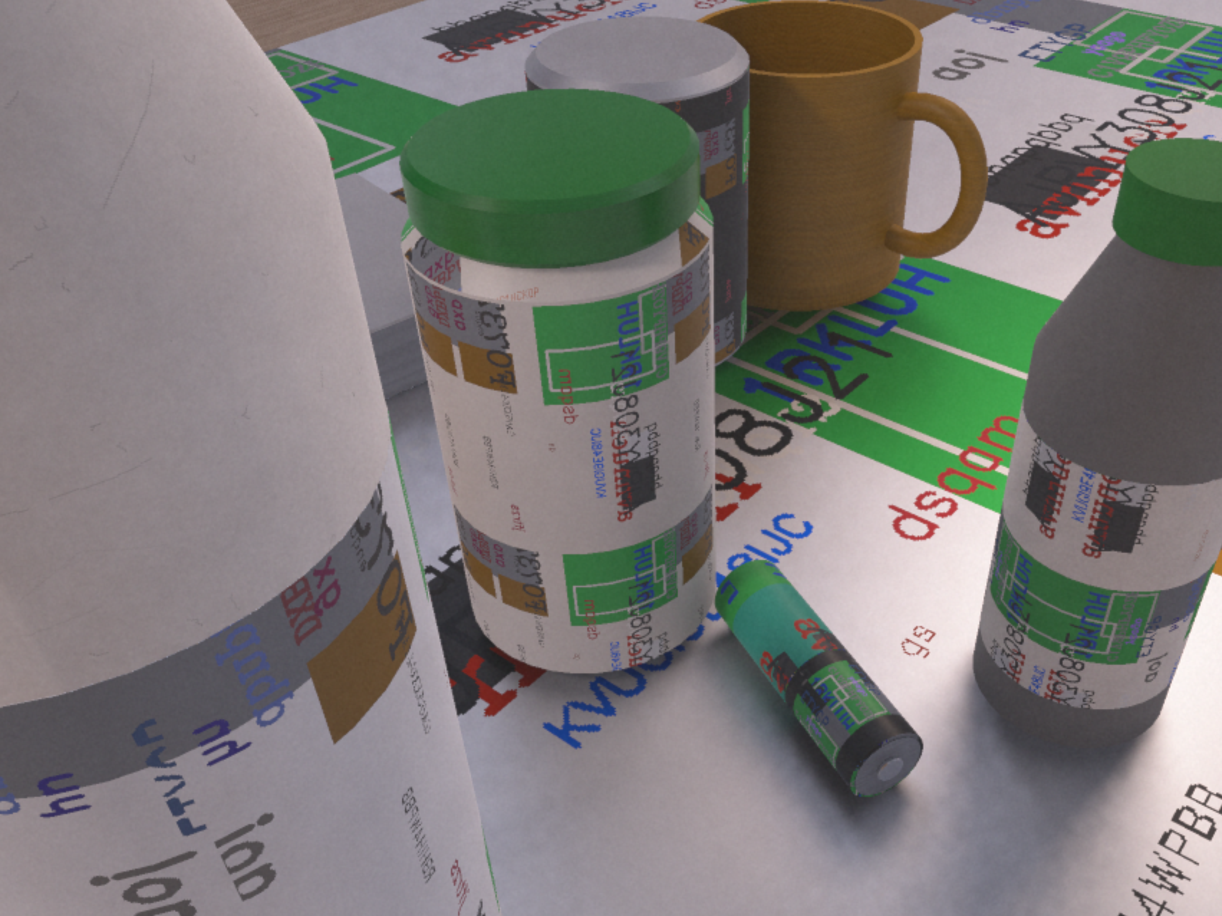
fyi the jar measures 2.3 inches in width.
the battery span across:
0.7 inches.
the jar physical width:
2.3 inches.
